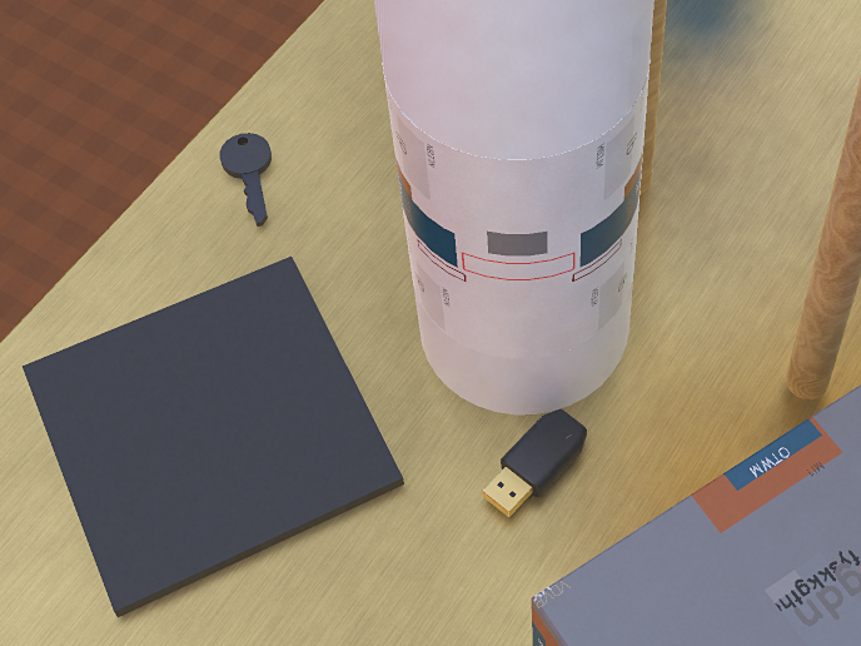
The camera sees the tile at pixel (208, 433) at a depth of 538 mm.
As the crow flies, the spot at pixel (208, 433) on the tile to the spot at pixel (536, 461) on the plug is 112 mm.
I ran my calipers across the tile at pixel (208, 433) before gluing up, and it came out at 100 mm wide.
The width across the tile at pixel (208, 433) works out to 100 mm.
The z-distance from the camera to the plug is 533 mm.
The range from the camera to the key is 605 mm.
